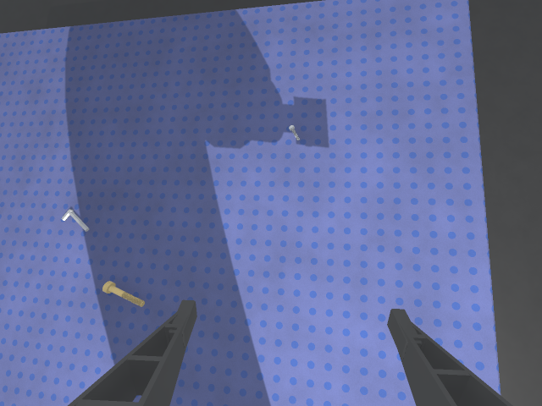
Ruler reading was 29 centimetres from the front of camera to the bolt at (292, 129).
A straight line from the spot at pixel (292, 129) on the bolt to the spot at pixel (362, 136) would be 7 centimetres long.
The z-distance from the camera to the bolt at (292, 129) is 29 centimetres.
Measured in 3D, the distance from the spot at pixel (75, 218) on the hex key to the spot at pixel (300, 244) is 24 centimetres.
